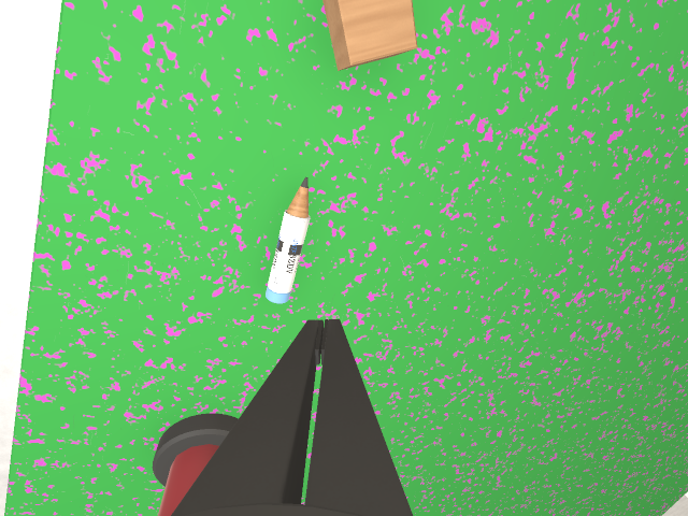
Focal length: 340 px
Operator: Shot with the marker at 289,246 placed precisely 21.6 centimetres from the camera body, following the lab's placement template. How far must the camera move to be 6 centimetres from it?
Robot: 15.6 centimetres
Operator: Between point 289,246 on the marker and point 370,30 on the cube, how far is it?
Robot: approximately 12.4 centimetres
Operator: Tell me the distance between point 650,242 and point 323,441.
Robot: approximately 36.9 centimetres
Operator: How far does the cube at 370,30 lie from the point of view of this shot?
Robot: approximately 16 centimetres
